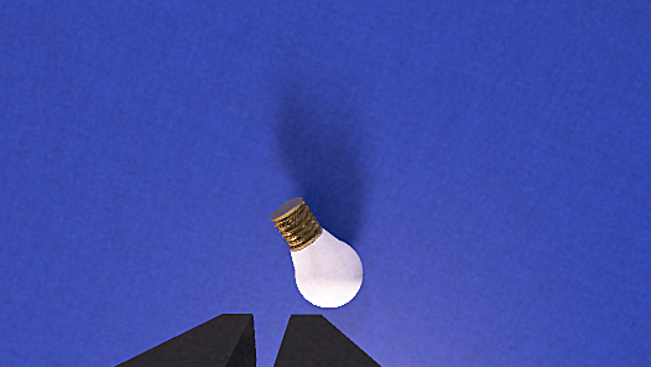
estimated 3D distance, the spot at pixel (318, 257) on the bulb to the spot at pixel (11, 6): 16.1 cm
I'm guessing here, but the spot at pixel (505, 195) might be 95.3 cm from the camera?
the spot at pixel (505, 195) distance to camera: 24.1 cm
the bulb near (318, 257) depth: 23.1 cm
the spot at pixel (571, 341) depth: 26.4 cm
